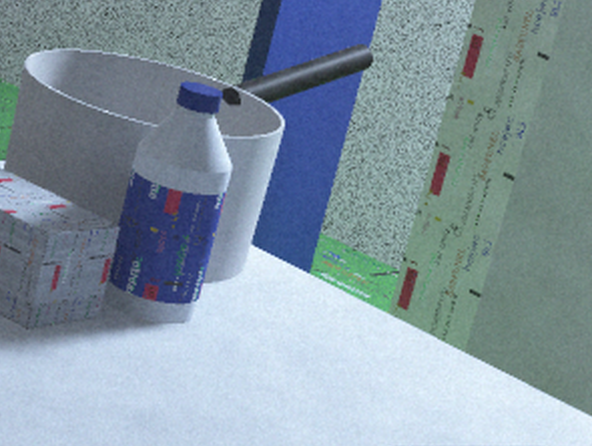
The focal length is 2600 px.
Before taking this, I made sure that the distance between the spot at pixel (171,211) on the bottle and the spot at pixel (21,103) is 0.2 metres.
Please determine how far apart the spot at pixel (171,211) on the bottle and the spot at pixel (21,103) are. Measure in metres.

0.2

